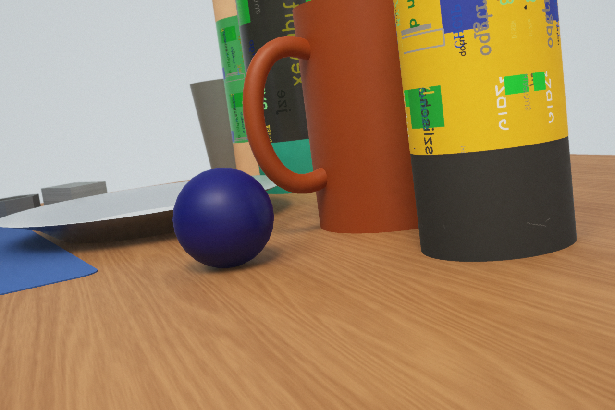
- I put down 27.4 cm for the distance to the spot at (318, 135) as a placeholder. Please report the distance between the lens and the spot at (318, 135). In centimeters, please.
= 35.7
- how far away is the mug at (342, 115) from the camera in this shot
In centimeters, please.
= 34.2
